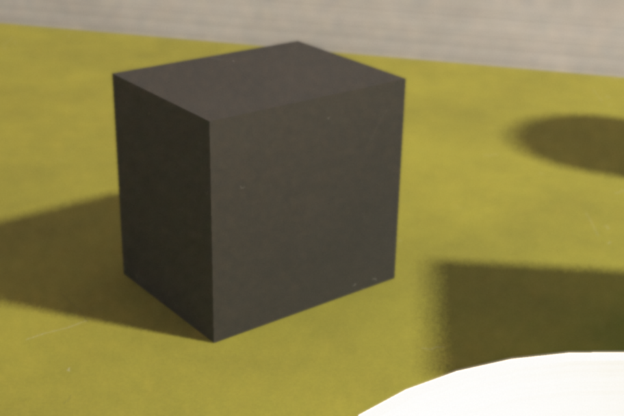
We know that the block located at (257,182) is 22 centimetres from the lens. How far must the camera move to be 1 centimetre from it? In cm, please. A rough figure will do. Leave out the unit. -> 21
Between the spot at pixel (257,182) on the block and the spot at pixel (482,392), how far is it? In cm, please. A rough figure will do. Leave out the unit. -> 8
